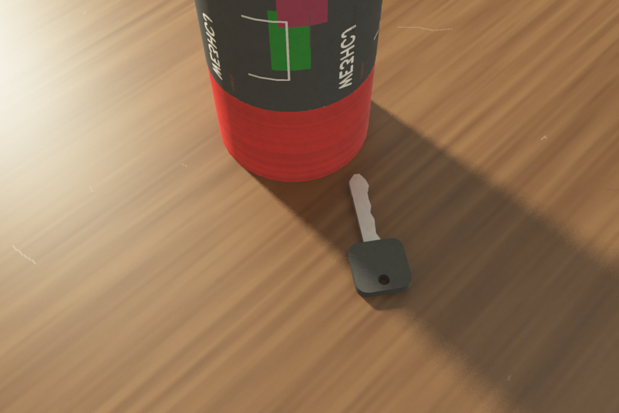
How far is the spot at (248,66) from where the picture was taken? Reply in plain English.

193 mm.

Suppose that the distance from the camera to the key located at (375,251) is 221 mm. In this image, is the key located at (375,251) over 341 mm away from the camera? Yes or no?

No.

